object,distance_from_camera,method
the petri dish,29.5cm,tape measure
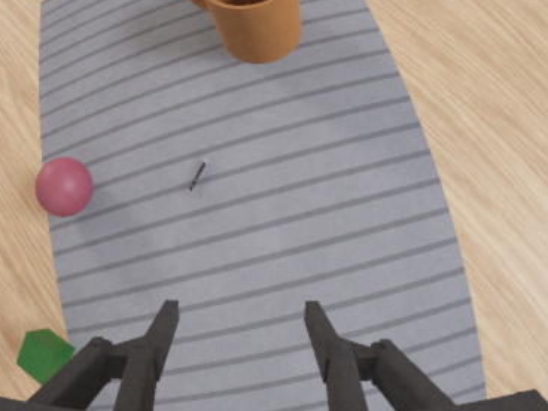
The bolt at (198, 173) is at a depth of 33.7cm.
